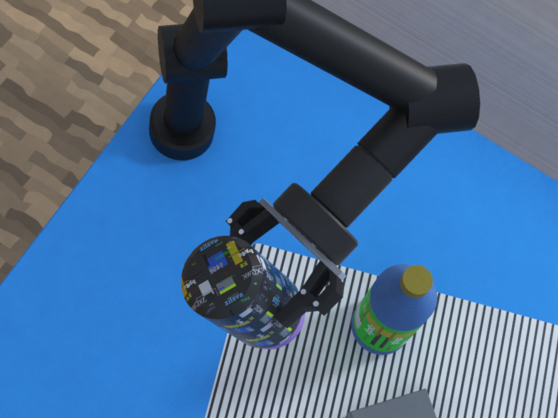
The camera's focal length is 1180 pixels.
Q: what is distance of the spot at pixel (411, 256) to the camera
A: 1.332 m
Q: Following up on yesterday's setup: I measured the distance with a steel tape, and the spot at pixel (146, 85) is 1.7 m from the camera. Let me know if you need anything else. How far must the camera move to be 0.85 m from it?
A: 0.85 m
